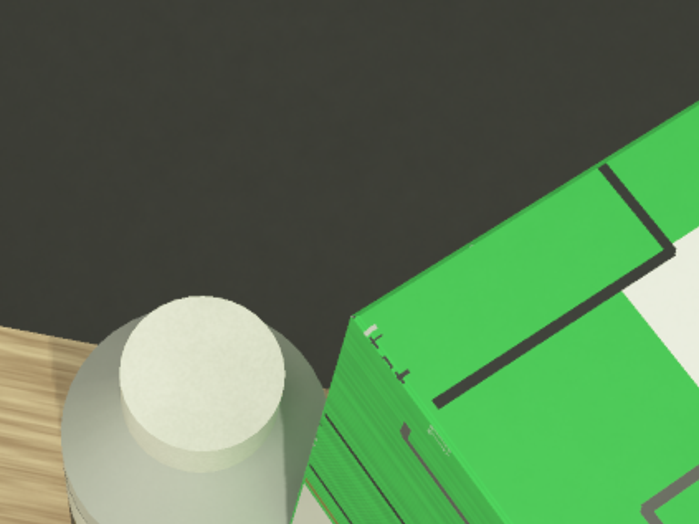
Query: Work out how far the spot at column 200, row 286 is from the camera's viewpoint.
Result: 116.4 cm
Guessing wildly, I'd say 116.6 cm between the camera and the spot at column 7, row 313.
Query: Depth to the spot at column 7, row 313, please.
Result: 114.1 cm
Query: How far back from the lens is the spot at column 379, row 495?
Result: 26.9 cm
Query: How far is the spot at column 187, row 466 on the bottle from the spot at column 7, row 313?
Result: 84.7 cm
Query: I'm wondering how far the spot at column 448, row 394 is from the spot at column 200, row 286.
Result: 93.9 cm
